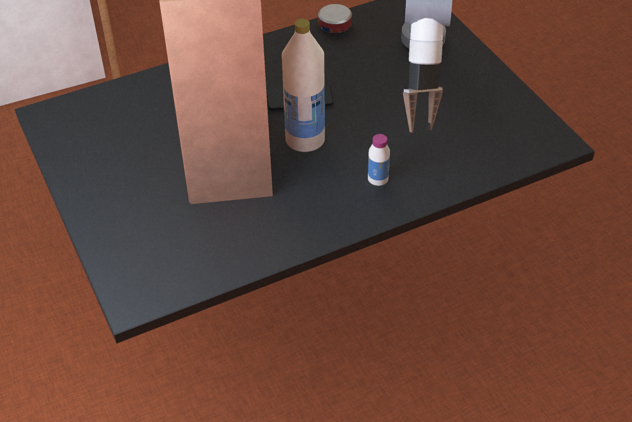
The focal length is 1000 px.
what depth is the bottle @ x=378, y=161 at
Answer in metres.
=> 2.07 m
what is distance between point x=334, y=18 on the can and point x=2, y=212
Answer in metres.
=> 1.33 m
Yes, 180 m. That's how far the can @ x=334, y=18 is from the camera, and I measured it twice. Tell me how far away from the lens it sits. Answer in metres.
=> That 180 m doesn't fit this picture. I'd estimate 2.48 m.
